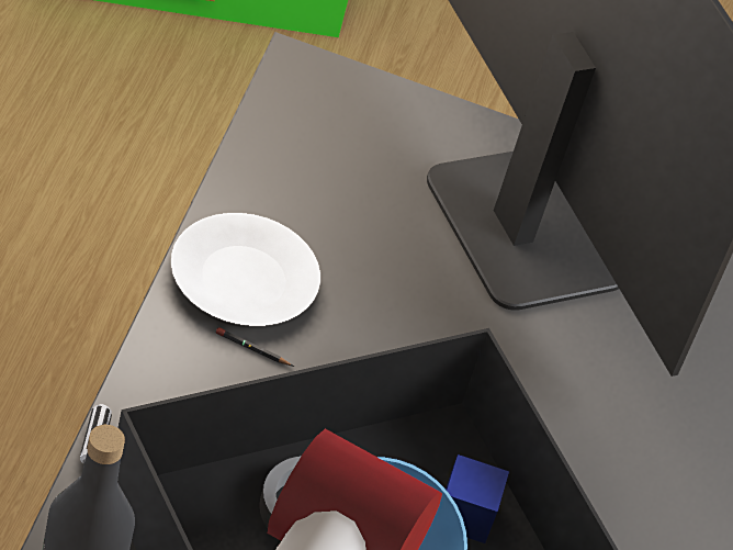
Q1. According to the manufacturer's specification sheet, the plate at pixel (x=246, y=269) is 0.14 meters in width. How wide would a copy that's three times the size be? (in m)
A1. 0.42 meters.

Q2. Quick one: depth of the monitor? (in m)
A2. 2.33 meters.

